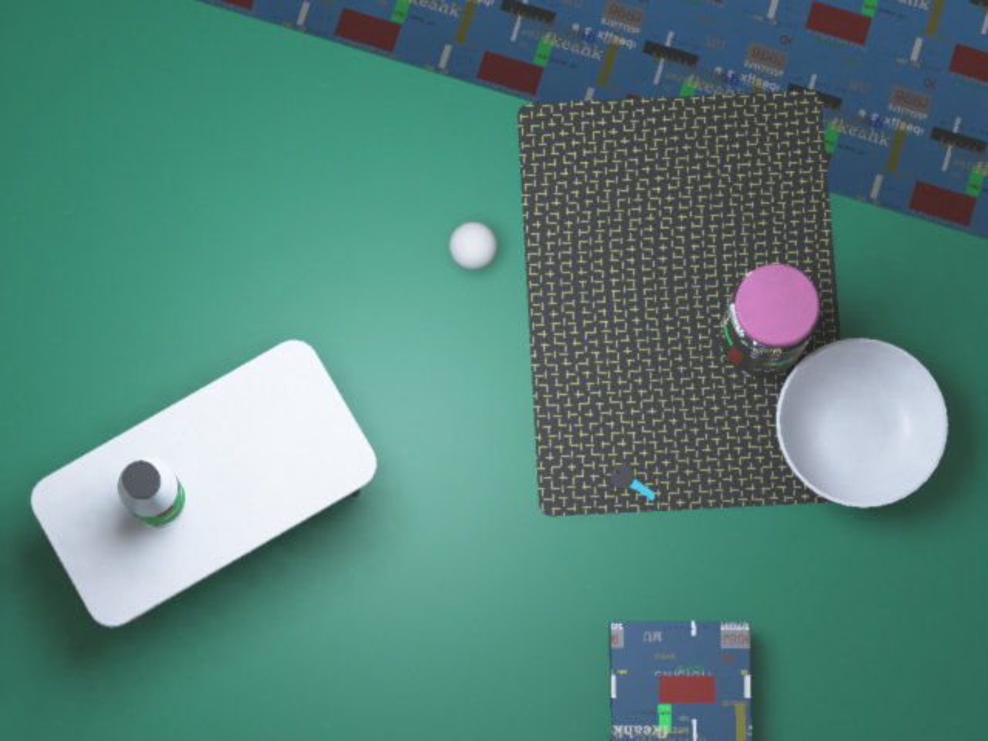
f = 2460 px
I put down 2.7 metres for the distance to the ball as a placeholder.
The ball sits 2.2 metres from the camera.
